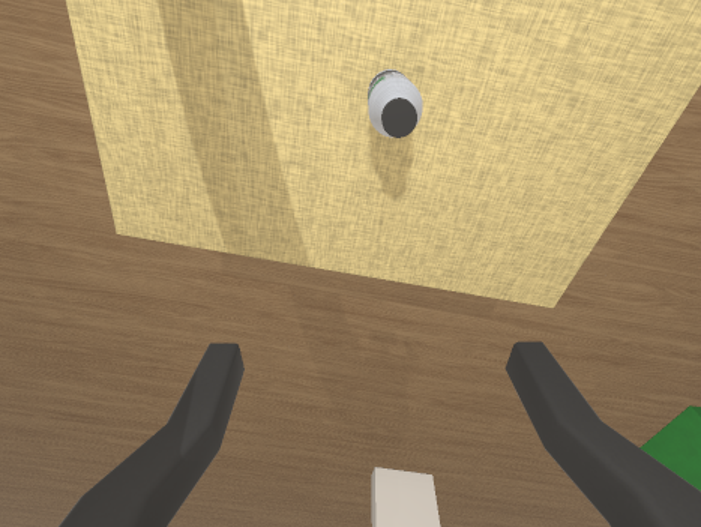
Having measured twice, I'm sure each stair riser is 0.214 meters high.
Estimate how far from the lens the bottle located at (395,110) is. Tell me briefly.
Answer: Roughly 0.296 meters from the viewpoint.
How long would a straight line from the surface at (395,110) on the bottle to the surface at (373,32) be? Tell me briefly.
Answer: ~0.173 meters
